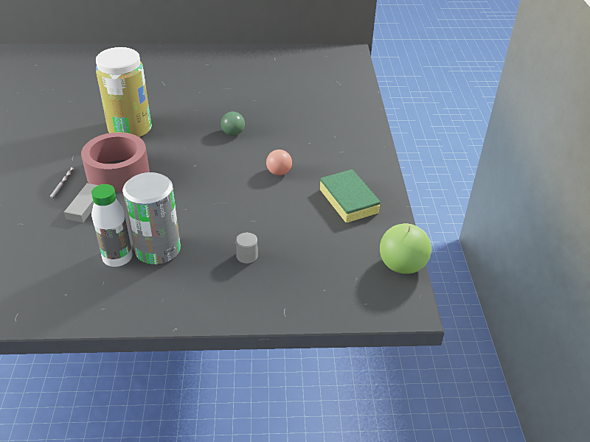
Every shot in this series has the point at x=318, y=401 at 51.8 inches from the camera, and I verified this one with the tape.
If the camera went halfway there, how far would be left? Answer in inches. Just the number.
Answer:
25.9
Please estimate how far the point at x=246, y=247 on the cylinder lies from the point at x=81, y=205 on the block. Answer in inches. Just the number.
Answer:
9.7
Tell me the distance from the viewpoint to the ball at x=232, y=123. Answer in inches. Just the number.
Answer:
40
